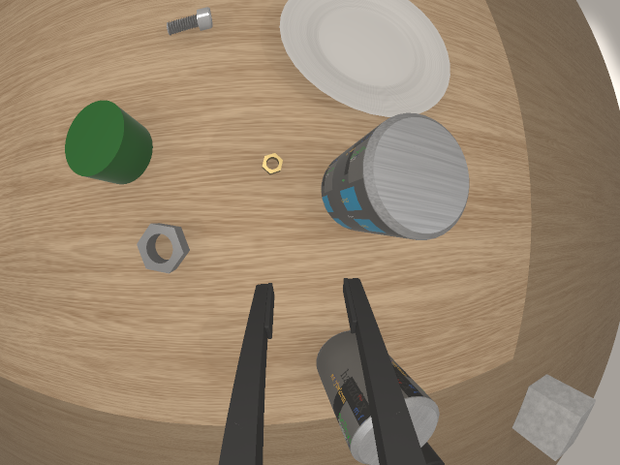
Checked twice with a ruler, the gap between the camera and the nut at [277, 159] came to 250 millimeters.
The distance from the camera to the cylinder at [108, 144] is 168 millimeters.
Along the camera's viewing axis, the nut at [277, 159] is 250 millimeters out.
